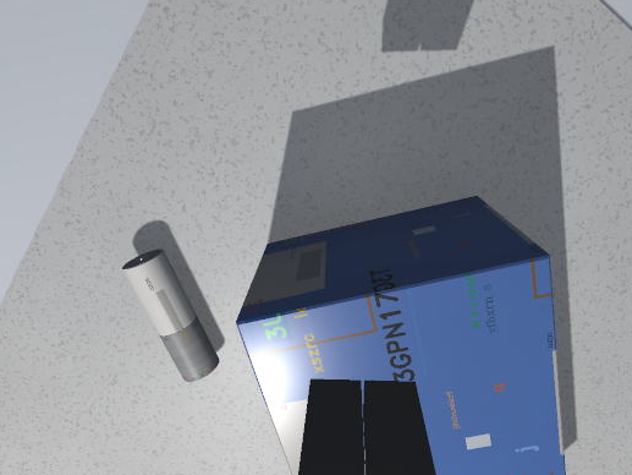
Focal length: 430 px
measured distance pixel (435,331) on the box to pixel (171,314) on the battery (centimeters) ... 13.4
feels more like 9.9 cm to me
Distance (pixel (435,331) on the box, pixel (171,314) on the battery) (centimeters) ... 13.4
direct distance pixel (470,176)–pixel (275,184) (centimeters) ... 9.6
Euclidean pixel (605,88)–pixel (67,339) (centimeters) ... 30.6
